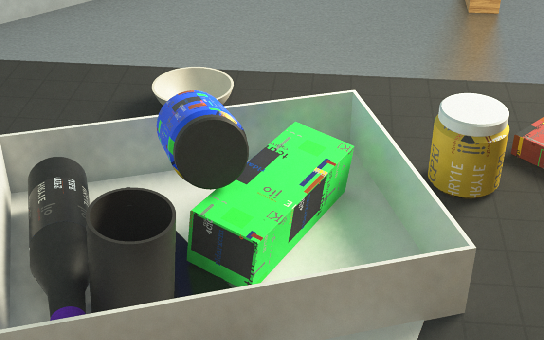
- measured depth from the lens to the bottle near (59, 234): 71.6 centimetres.
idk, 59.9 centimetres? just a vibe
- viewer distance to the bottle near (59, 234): 71.6 centimetres.
